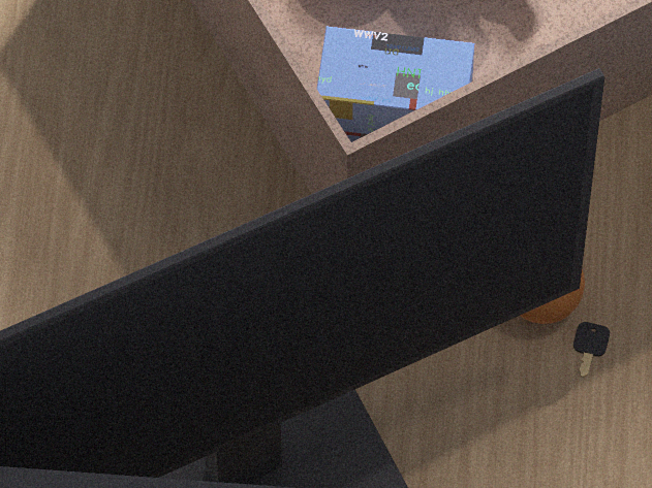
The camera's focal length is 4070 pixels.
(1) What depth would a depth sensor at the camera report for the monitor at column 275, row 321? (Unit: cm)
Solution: 296 centimetres
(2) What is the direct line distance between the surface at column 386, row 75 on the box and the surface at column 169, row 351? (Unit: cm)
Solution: 48 centimetres
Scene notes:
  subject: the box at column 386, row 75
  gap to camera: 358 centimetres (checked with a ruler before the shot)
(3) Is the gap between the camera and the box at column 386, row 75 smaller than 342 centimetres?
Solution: no
